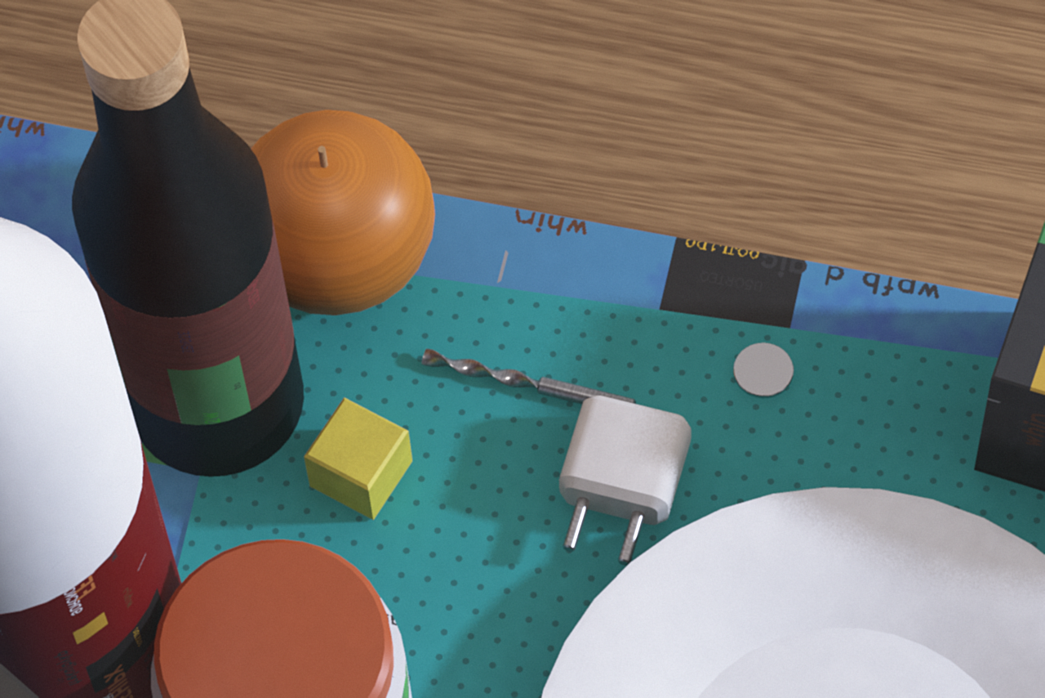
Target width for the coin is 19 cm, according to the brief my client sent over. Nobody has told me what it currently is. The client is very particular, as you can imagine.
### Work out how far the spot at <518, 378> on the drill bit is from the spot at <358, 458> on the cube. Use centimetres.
6.9 cm.

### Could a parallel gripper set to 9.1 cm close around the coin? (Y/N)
Y.

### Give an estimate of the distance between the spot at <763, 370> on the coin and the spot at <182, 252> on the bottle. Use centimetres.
23.5 cm.

